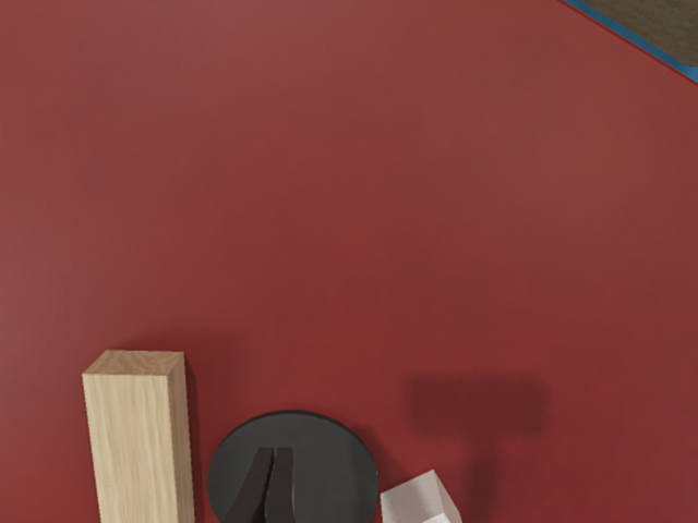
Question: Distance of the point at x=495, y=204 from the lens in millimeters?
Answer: 225 millimeters

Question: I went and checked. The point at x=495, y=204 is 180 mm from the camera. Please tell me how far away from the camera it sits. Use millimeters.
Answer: 180 millimeters

